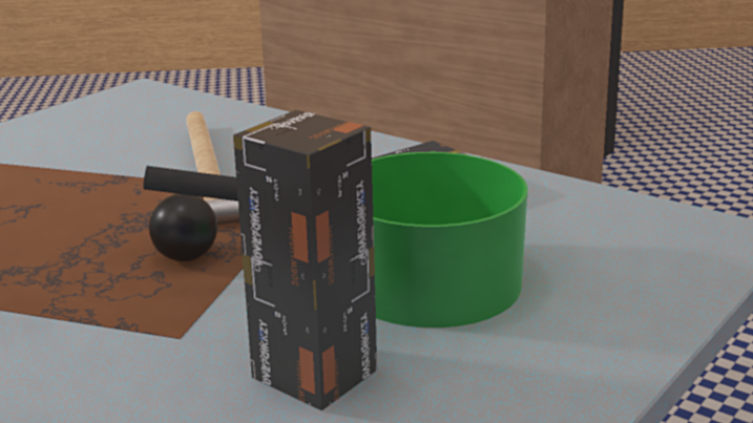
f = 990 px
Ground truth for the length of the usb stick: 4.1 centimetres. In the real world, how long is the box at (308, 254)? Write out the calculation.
Distance from the camera: about 73.4 cm
Opposite edges: (301, 111), (309, 404)
Size in the image = sqrt((309 - 301)^2 + (404 - 111)^2) = 293 px
Real size = distance from the camera * size in the image / focal length = 73.4 * 293 / 990 = 21.7 cm
